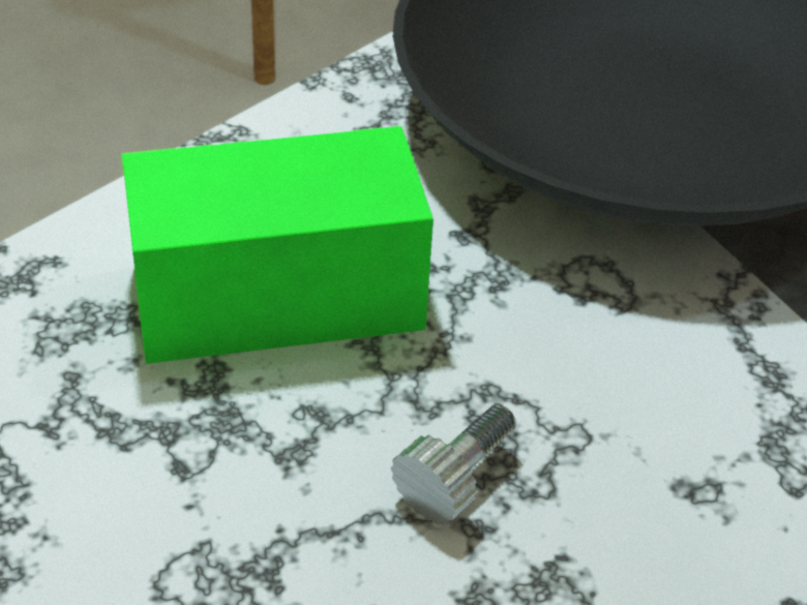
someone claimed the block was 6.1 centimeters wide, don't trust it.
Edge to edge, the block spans 7.2 centimeters.
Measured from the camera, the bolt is 32.1 centimeters away.
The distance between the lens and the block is 34.7 centimeters.
